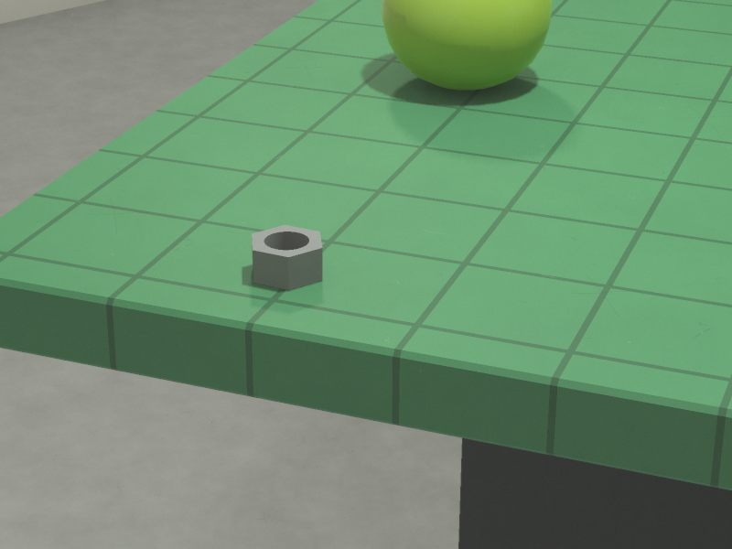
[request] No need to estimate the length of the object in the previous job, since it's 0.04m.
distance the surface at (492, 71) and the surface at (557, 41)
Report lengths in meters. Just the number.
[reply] 0.11
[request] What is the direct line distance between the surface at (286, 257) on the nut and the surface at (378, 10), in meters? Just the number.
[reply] 0.36
